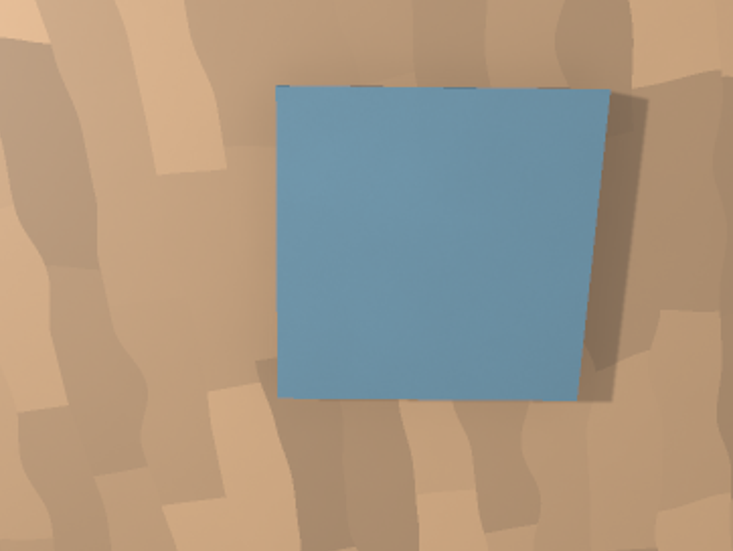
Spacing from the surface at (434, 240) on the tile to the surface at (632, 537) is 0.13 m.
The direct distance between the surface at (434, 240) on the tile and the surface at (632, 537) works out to 0.13 m.
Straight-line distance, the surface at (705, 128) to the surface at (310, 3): 0.122 m.
